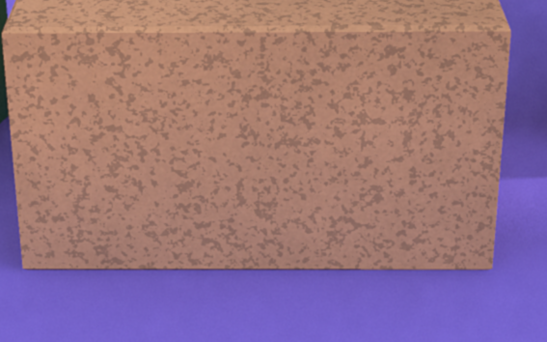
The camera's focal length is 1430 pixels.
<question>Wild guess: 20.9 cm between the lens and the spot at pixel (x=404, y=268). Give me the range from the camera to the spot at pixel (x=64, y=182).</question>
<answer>24.7 cm</answer>
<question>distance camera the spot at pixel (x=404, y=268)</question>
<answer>25.6 cm</answer>
